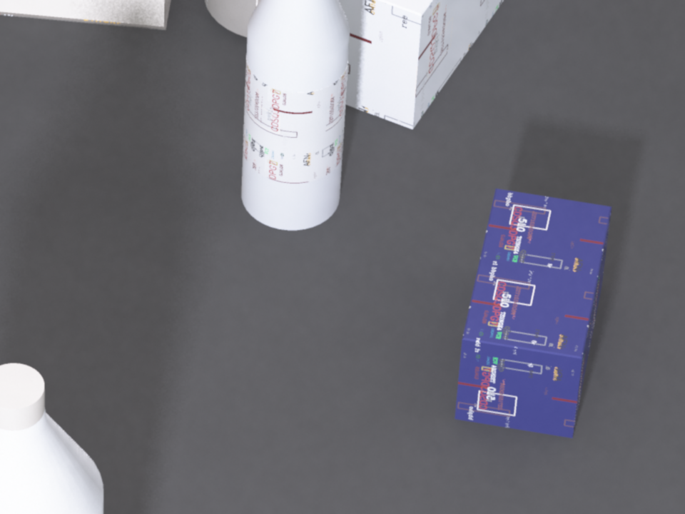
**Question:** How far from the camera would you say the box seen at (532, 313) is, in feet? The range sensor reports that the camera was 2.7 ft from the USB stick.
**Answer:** 8.1

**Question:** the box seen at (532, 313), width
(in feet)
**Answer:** 0.2

